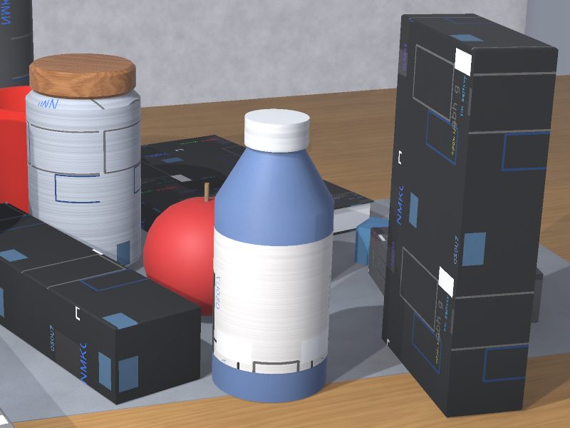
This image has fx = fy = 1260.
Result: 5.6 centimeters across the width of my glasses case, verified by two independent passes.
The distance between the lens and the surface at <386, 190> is 93.2 centimeters.
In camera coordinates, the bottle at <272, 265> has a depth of 57.4 centimeters.
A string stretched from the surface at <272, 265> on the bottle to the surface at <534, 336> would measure 18.2 centimeters.
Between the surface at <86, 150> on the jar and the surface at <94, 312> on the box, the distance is 14.4 centimeters.
